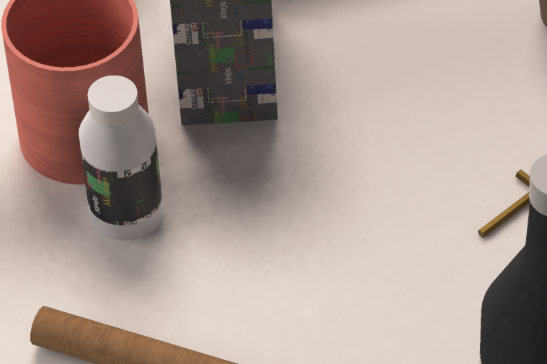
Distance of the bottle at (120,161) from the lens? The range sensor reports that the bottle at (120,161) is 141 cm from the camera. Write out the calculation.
Depth ~ 141.0 cm (from the question)
There's nothing to calculate: the depth is 141.0 cm.
